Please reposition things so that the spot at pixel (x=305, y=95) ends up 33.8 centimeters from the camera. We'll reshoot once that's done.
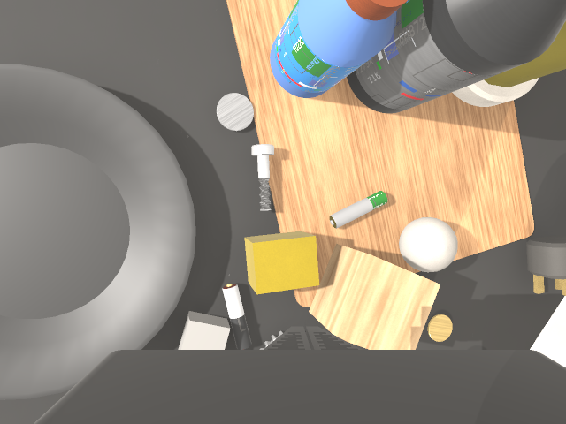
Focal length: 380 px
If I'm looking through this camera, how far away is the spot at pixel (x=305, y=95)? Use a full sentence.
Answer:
Measured from the camera, the spot at pixel (x=305, y=95) is 26.6 centimeters away.
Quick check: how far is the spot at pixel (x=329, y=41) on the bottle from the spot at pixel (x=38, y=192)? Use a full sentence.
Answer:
The spot at pixel (x=329, y=41) on the bottle and the spot at pixel (x=38, y=192) are 19 centimeters apart.
